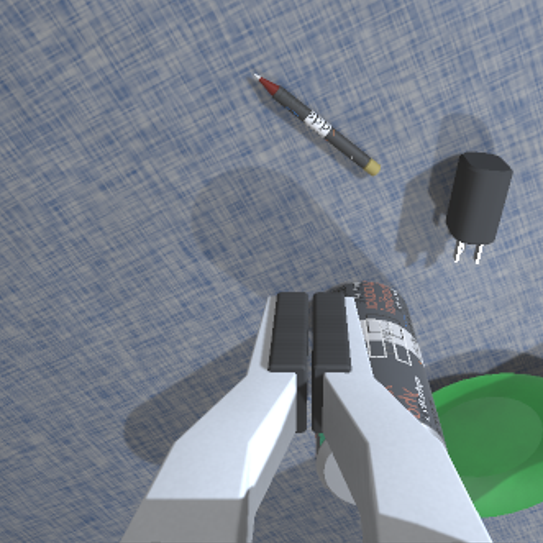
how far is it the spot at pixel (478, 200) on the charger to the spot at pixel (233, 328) 19 centimeters
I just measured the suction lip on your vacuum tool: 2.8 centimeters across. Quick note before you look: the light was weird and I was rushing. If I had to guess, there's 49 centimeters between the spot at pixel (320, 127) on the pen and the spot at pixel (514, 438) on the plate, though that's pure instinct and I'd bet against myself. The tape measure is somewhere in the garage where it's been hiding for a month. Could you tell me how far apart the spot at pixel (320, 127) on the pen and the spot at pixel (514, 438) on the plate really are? 30.3 centimeters
